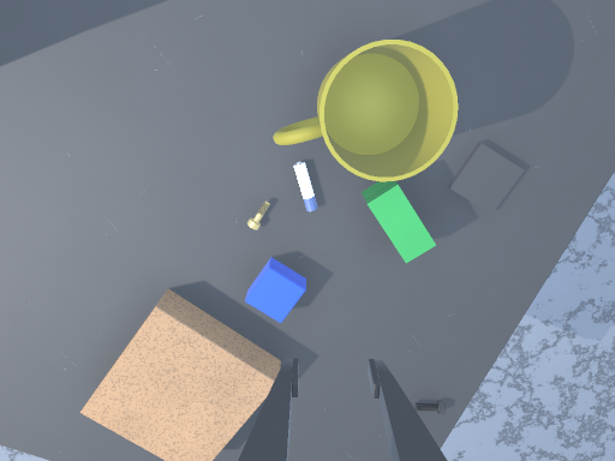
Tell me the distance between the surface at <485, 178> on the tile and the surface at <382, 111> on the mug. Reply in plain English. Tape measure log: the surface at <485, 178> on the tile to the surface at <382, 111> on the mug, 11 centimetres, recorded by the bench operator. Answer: Straight line: 11 centimetres.
